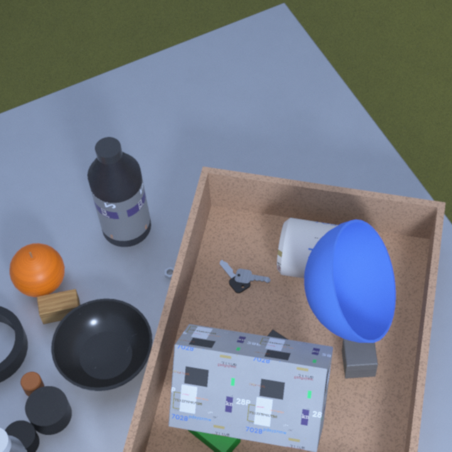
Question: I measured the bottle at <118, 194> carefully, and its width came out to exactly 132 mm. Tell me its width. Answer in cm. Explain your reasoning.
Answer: True span = 13.2 cm (given)
There's nothing to calculate: the width is 13.2 cm.
